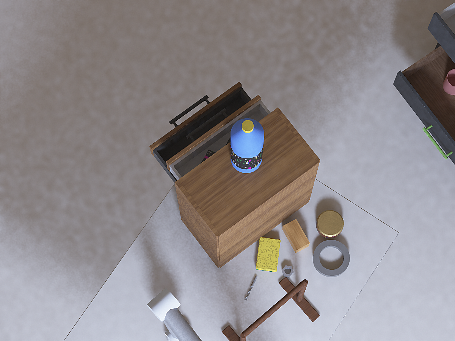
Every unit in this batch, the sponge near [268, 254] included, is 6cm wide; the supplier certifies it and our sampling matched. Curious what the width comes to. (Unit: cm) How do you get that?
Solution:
Physical size ~ 6.0 cm (your figure)
There's nothing to calculate: the width is 6.0 cm.
